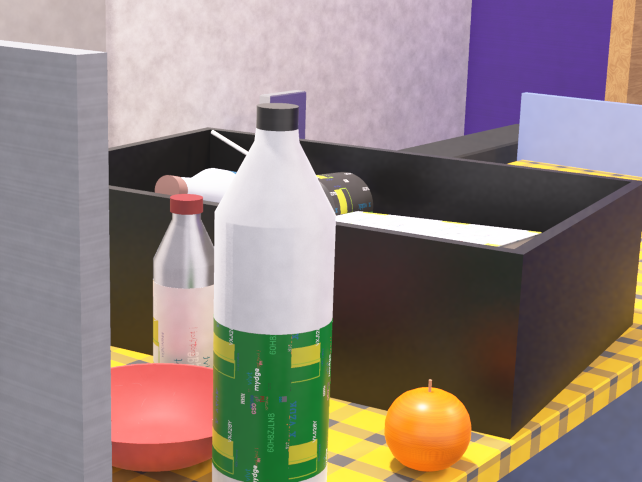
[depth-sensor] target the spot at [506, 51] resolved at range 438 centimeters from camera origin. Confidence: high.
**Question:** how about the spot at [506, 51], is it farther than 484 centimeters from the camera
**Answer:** nope

